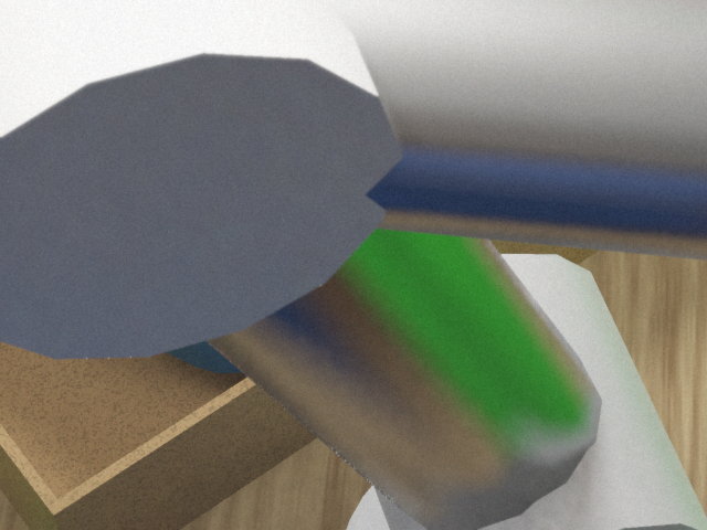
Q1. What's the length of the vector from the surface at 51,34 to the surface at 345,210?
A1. Around 8.7 centimetres.

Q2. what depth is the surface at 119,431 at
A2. Around 87.8 centimetres.

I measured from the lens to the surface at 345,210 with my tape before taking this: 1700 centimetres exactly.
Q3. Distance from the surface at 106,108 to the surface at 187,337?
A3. Around 9.2 centimetres.

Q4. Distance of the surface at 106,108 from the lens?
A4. Around 40.2 centimetres.

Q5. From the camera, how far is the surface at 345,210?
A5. It looks closer to 45.7 centimetres, so I'd double-check that 1700 centimetres.

